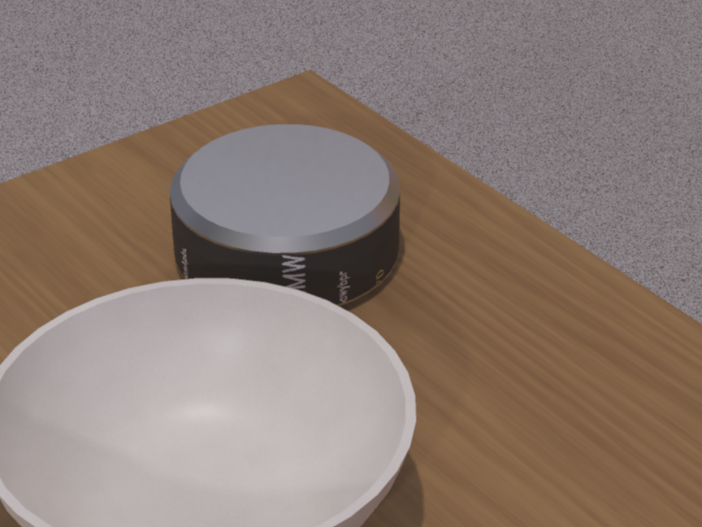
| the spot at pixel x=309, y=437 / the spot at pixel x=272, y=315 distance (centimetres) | 4.3 |
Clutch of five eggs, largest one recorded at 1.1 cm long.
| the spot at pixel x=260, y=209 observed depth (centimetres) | 60.4 |
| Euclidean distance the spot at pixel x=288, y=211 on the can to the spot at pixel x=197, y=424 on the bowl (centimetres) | 9 |
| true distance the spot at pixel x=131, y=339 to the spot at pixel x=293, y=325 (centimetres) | 5.4 |
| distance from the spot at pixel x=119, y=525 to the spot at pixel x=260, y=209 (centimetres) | 13.8 |
